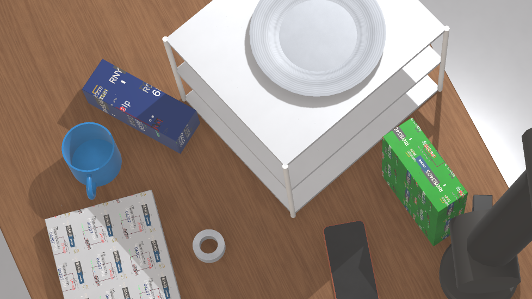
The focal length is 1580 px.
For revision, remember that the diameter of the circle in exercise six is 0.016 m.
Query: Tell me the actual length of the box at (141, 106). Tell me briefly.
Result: The true length of the box at (141, 106), not its pixel size, is 0.21 m.
